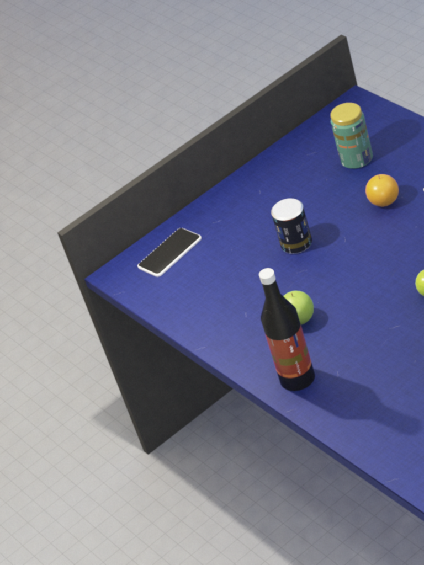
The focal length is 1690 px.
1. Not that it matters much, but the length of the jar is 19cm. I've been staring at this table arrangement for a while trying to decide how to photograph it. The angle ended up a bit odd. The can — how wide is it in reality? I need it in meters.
roughly 0.09 m
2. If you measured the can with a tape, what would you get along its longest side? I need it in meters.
roughly 0.15 m
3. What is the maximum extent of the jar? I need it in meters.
0.19 m
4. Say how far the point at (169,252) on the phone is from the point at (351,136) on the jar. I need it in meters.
roughly 0.61 m
